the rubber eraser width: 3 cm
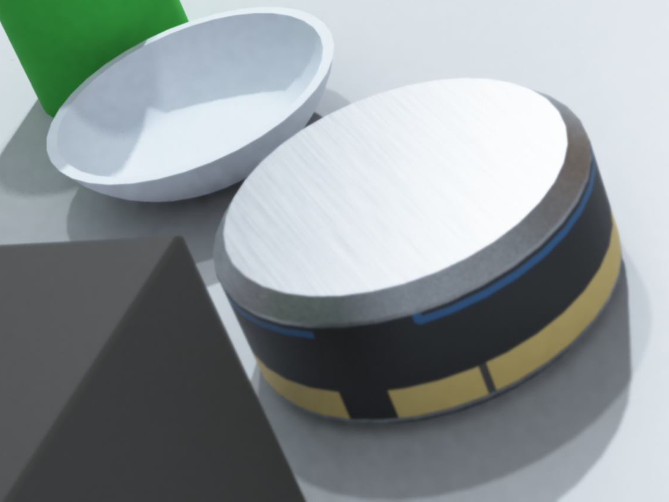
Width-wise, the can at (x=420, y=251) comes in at 8 cm.
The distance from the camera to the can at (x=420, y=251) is 39 cm.
